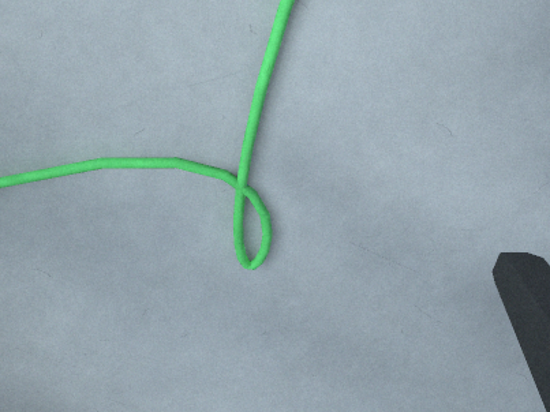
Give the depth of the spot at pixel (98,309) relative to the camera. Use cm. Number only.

26.6

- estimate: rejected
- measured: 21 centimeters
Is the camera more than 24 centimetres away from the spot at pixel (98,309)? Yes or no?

No

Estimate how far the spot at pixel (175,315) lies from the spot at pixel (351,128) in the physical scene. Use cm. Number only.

10

